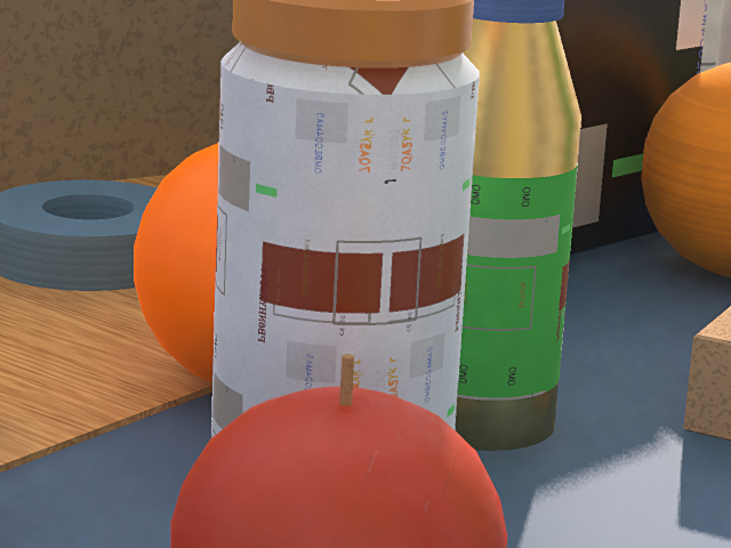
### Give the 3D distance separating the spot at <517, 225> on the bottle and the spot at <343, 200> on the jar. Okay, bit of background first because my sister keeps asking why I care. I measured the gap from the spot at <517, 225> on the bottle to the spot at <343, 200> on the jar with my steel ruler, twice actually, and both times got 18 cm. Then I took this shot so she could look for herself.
18 cm.

